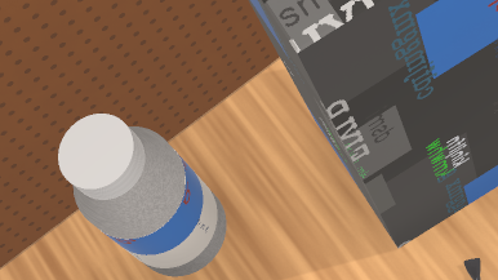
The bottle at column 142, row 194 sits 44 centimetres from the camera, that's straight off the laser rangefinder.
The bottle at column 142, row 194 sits 44 centimetres from the camera.
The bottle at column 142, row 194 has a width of 4.1 centimetres.
